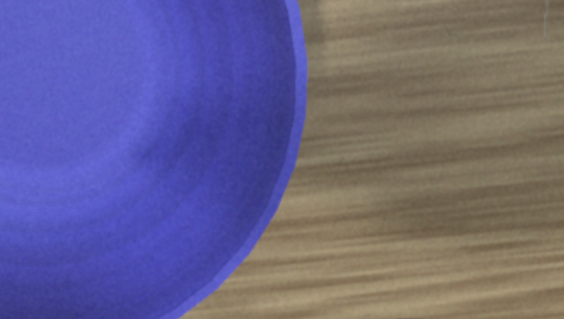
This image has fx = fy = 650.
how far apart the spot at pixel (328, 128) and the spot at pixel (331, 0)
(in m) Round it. 0.04
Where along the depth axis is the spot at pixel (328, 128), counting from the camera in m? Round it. 0.22
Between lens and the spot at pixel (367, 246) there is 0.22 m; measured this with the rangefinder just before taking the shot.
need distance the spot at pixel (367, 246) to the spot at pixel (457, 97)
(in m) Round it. 0.06
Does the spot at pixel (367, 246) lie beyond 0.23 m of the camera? Nope
